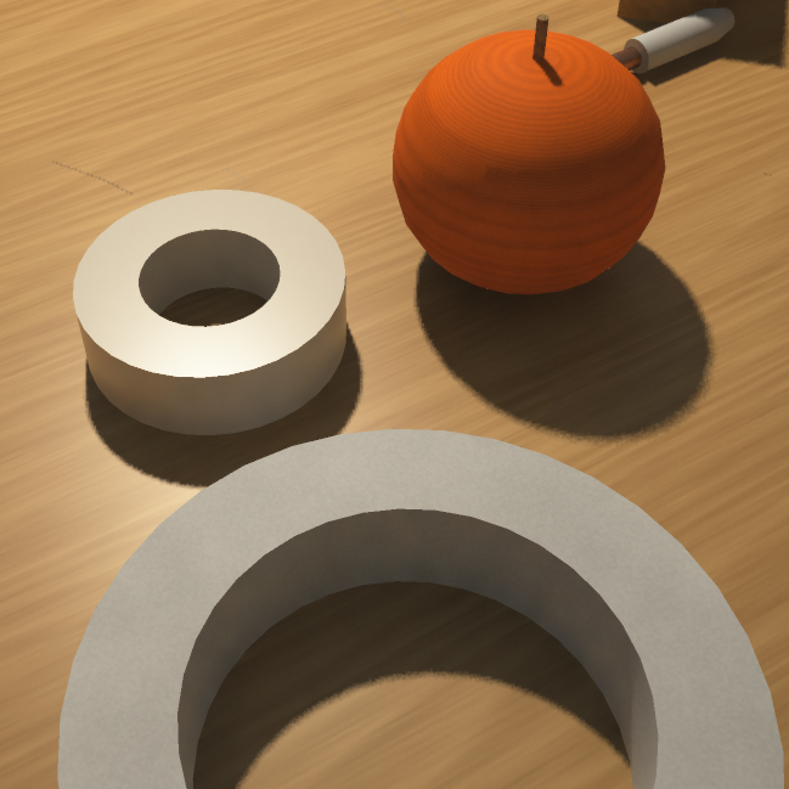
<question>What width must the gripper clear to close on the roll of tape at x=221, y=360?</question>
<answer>approx. 5.9 centimetres</answer>
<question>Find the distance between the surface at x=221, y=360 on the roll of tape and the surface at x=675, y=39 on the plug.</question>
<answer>approx. 18.3 centimetres</answer>
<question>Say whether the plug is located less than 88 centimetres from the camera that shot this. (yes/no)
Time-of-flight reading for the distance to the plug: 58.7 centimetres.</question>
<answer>yes</answer>
